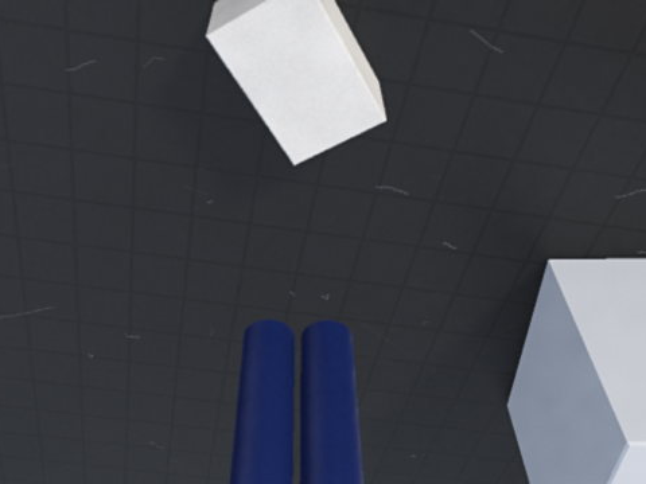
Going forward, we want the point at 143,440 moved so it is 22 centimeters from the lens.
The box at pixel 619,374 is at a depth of 24 centimeters.
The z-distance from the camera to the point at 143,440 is 36 centimeters.
